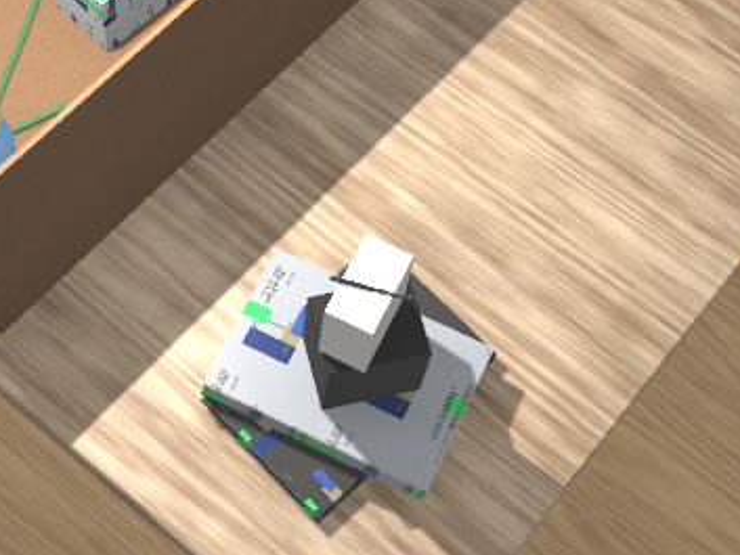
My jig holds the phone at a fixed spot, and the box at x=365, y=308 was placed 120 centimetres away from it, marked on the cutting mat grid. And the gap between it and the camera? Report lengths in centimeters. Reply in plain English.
The range from the camera to the box at x=365, y=308 is 120 centimetres.

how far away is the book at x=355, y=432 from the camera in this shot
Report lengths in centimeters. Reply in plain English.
The book at x=355, y=432 has a depth from the camera of 134.1 centimetres.

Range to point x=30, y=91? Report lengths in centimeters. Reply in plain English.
The range from the camera to point x=30, y=91 is 148.7 centimetres.

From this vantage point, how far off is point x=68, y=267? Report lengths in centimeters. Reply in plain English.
The distance from the camera to point x=68, y=267 is 141.4 centimetres.

